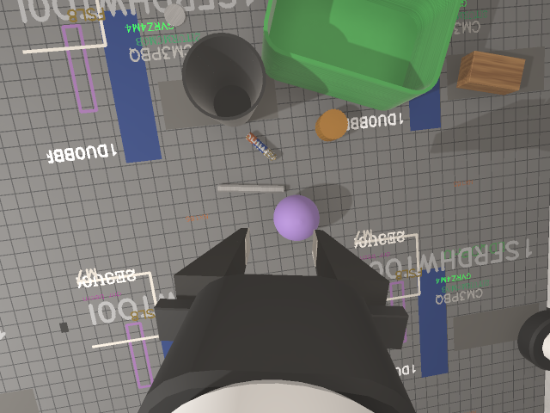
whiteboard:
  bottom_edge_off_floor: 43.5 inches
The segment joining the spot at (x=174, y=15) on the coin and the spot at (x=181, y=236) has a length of 10.5 inches.
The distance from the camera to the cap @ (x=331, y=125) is 12.2 inches.
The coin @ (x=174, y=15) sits 11.7 inches from the camera.
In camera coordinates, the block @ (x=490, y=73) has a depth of 12.6 inches.
